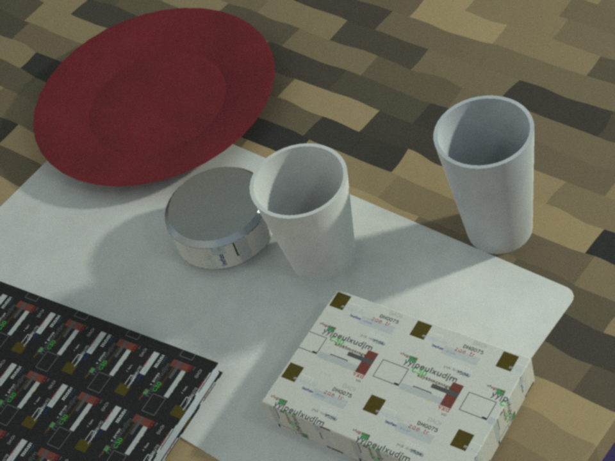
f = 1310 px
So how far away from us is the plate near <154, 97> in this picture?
117.7cm, roughly.

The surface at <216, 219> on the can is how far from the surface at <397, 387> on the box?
Roughly 21.7cm in a straight line.

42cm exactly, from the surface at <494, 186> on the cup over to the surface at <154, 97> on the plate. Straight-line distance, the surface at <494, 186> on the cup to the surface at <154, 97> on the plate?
42cm

